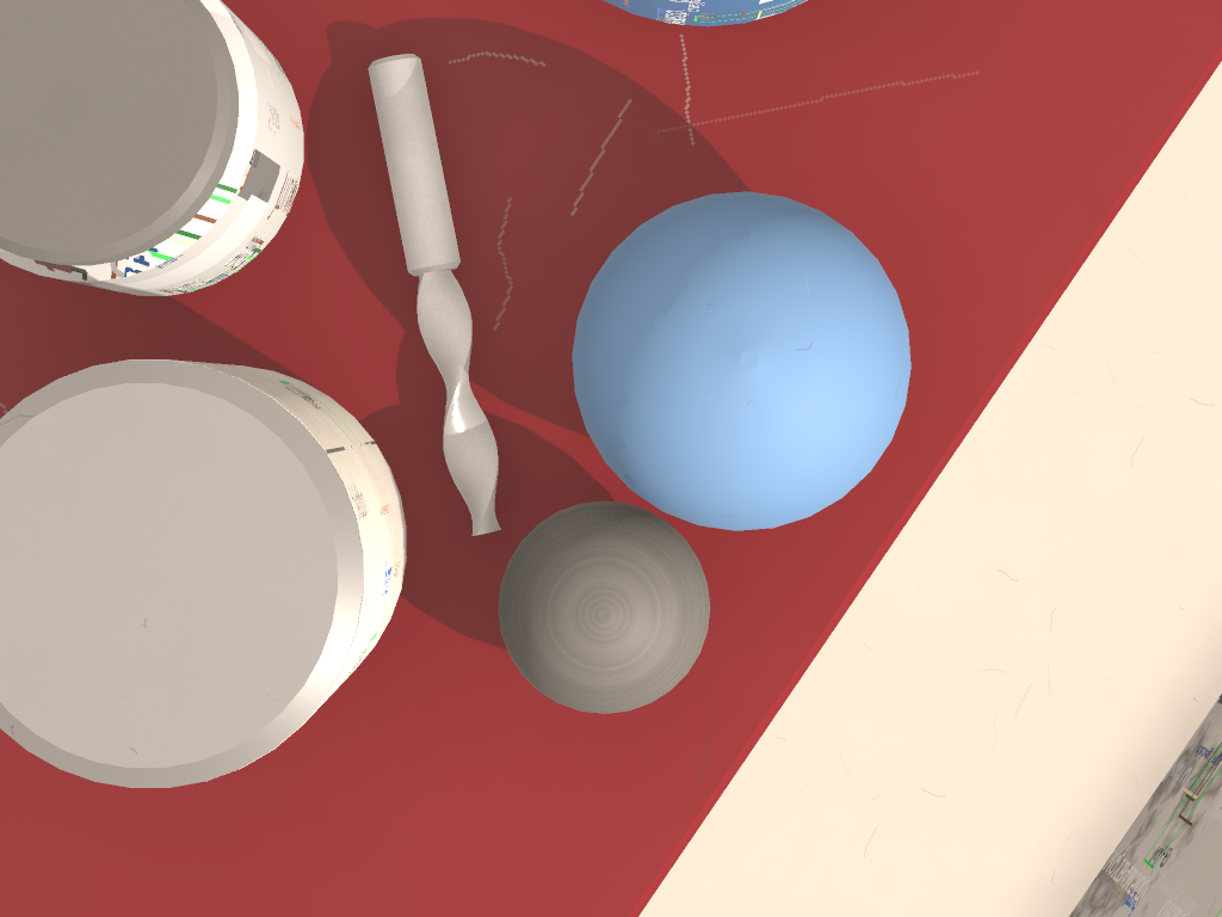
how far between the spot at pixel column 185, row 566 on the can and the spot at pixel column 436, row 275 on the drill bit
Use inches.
4.7 inches.
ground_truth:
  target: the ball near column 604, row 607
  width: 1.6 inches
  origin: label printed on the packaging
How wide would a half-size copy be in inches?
0.8 inches.
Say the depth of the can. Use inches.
18.5 inches.
